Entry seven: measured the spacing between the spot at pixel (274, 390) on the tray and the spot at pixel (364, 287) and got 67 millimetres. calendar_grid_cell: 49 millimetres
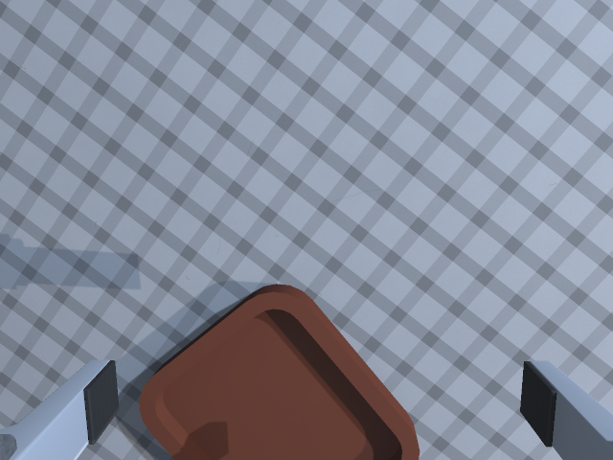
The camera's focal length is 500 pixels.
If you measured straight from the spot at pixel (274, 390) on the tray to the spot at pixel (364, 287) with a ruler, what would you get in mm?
67 millimetres.
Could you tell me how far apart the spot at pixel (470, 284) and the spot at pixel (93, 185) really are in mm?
182 millimetres.
